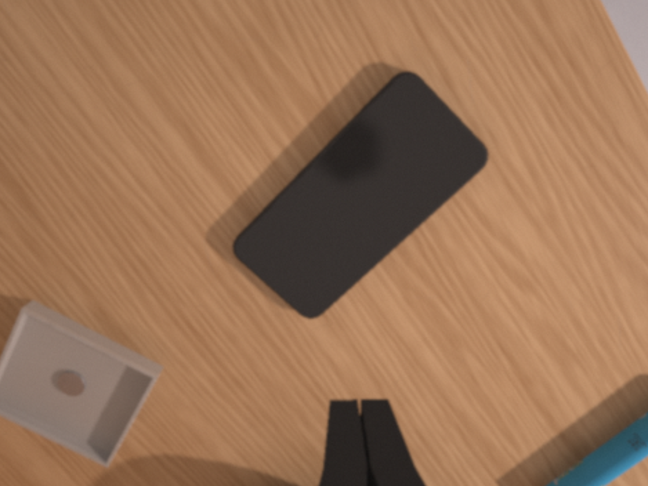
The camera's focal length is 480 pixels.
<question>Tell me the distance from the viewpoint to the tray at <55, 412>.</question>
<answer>The camera is separated from the tray at <55, 412> by 32.3 cm.</answer>
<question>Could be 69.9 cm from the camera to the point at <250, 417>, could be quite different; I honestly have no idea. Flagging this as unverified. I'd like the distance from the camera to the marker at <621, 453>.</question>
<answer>Seen from the camera, the marker at <621, 453> lies at a depth of 30.5 cm.</answer>
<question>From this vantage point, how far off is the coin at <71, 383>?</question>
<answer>In camera coordinates, the coin at <71, 383> has a depth of 31.3 cm.</answer>
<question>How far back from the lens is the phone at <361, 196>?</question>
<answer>The distance from the camera to the phone at <361, 196> is 26.2 cm.</answer>
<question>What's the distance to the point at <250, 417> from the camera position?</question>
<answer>The depth of the point at <250, 417> is 32.4 cm.</answer>
